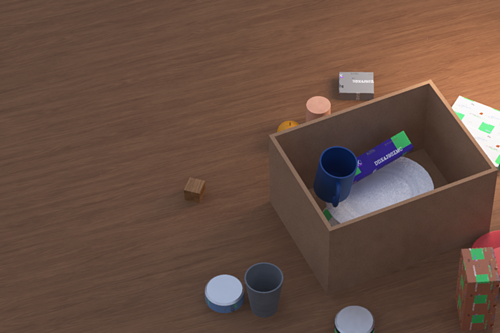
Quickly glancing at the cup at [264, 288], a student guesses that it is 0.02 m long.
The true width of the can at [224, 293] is 0.08 m.
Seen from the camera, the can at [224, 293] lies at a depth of 3.67 m.
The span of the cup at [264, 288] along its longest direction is 0.12 m.
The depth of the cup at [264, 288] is 3.69 m.
